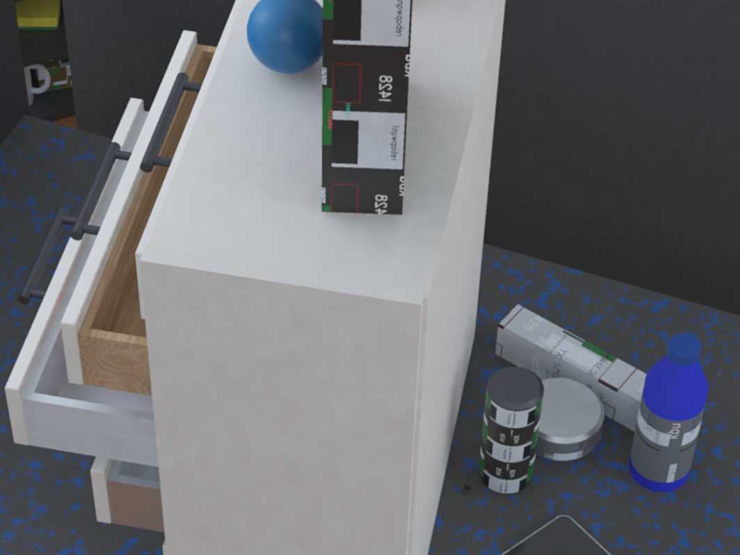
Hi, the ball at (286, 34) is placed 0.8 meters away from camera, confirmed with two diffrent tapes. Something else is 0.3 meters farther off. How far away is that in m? It works out to 1.1 meters.
